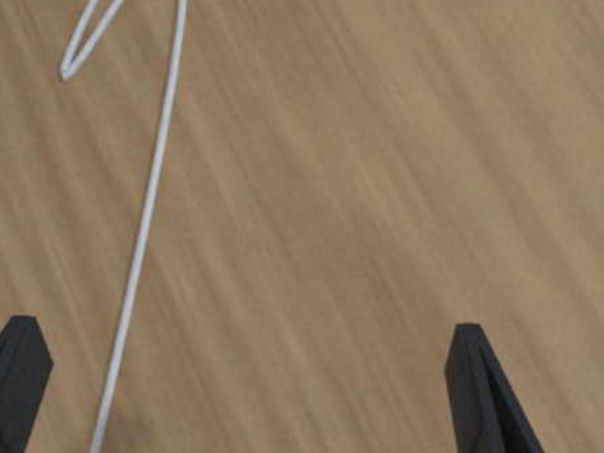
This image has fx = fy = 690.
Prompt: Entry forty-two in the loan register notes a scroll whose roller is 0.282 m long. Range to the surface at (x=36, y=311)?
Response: 0.254 m.

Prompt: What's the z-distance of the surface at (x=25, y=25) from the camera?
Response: 0.28 m, roughly.

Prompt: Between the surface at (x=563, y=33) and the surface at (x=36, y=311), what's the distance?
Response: Straight line: 0.217 m.

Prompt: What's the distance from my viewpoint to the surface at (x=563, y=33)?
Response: The surface at (x=563, y=33) sits about 0.252 m away.

